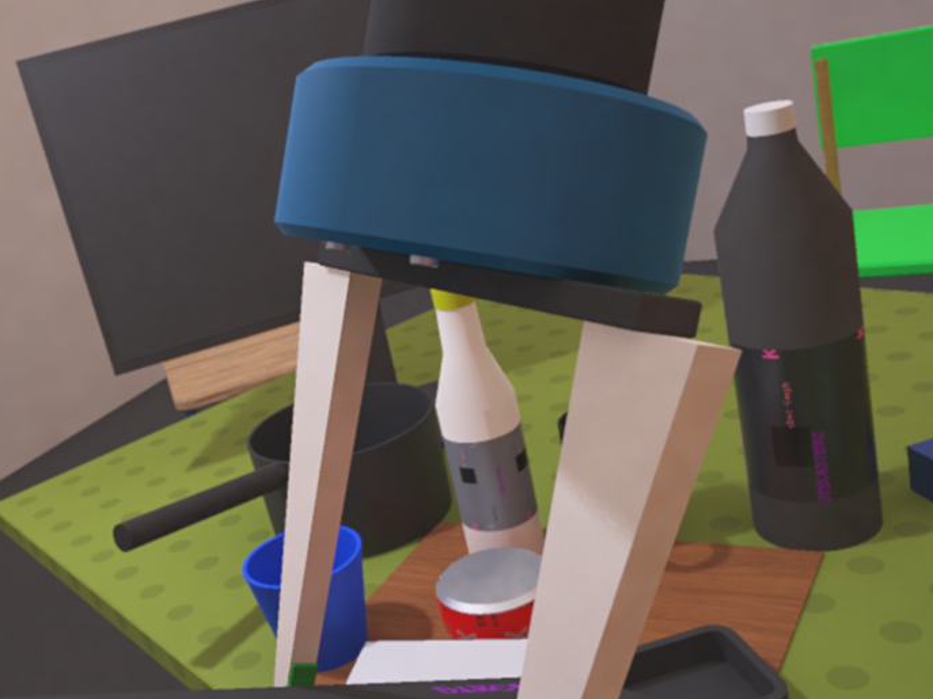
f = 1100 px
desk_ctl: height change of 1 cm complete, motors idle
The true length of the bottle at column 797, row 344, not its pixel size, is 31.5 cm.
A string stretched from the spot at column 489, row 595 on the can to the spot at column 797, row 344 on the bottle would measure 26.7 cm.
